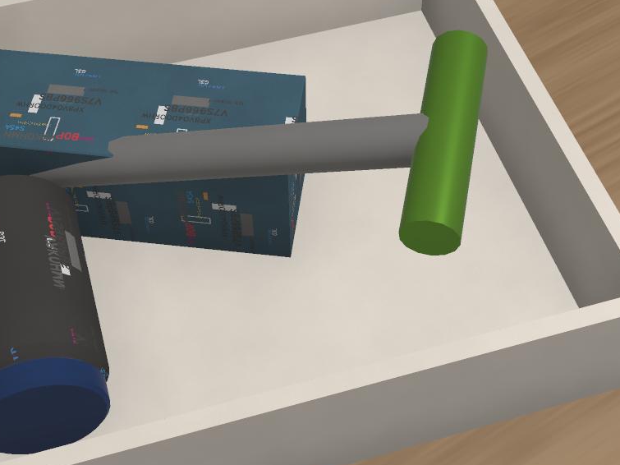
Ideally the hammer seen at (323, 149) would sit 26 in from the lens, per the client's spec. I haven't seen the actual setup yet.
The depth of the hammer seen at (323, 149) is 20.5 in.
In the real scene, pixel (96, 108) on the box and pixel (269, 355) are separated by 6.2 in, point to point.
